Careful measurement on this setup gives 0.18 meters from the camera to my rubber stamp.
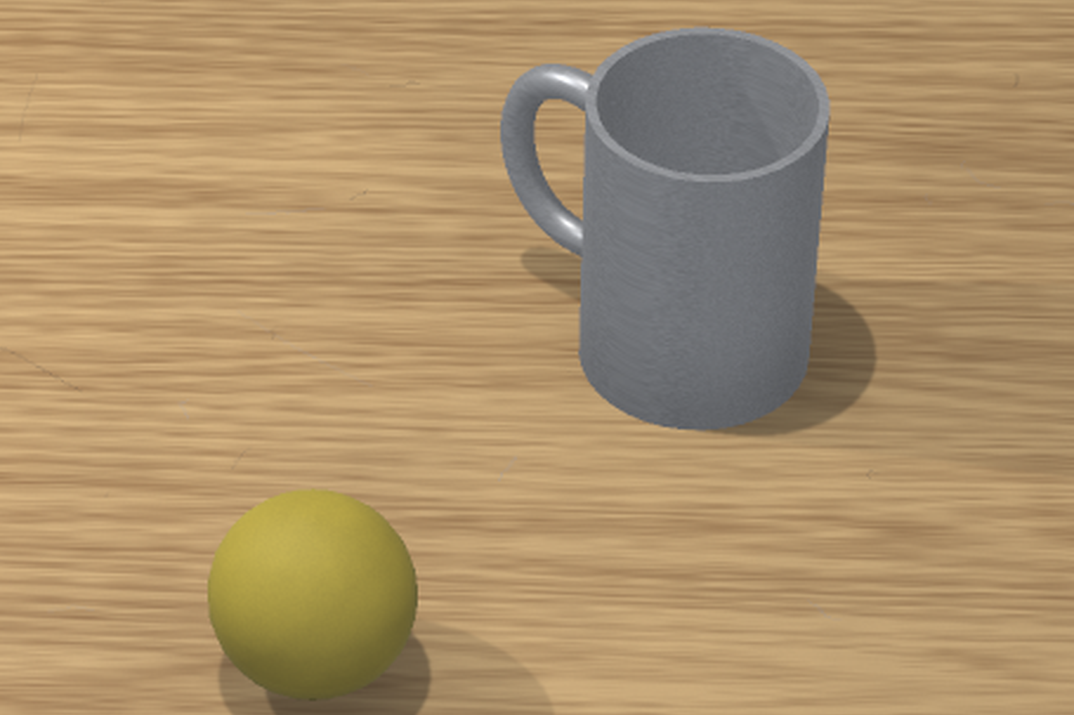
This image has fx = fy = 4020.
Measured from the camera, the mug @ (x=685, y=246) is 1.117 meters away.
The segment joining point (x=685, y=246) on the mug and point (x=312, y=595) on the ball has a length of 0.155 meters.
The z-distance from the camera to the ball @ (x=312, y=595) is 1.055 meters.
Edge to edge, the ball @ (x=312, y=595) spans 0.055 meters.
